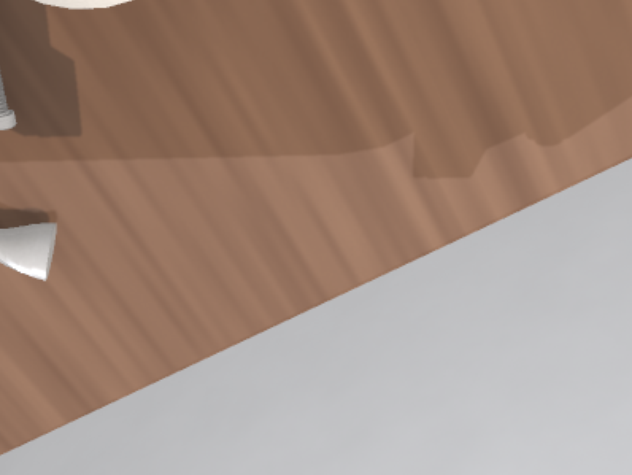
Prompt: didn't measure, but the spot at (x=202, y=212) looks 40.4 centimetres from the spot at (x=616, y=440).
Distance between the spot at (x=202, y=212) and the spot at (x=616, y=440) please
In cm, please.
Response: 39.4cm

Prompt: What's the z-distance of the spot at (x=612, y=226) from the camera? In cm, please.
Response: 65.6cm

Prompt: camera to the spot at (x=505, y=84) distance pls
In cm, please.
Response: 16.4cm

